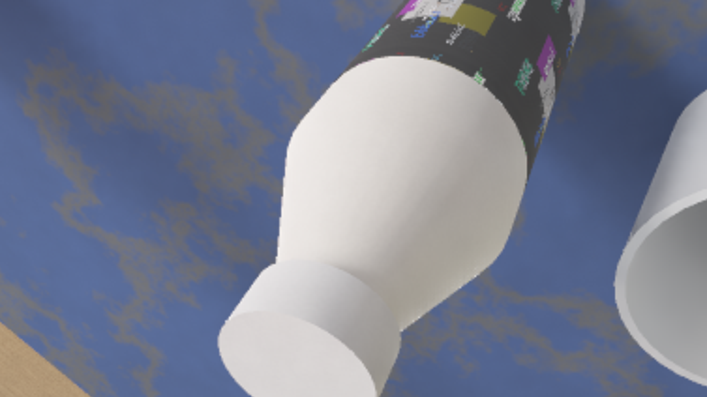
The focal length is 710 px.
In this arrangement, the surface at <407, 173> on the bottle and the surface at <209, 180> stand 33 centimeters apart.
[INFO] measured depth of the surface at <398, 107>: 20 centimeters
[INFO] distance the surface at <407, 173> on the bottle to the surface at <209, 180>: 33 centimeters
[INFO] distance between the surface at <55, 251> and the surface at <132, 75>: 23 centimeters
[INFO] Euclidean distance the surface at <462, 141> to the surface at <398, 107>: 2 centimeters
